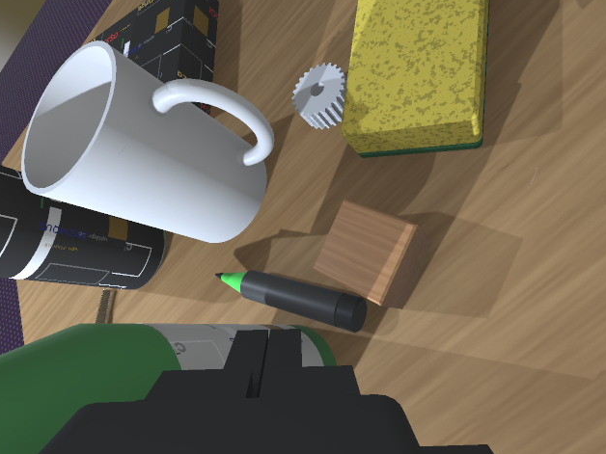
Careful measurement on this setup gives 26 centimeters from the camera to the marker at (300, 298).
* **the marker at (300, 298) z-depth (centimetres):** 26
